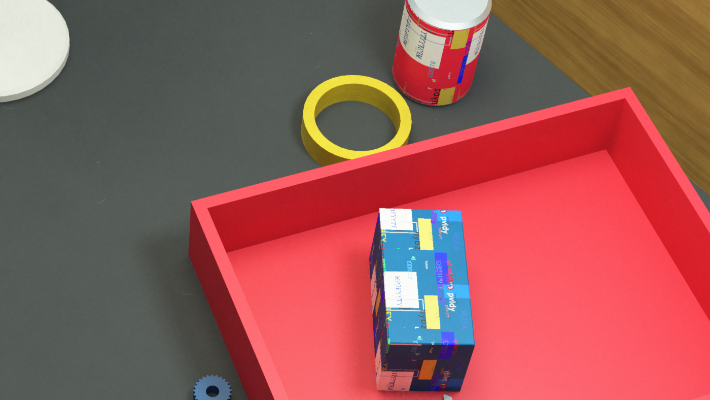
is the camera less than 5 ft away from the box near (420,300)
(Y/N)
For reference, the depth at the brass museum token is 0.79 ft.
Y
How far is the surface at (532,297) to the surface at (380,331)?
approx. 0.5 ft
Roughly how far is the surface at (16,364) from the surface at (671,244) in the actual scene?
approx. 1.8 ft
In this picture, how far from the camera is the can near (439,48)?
approx. 4.6 ft
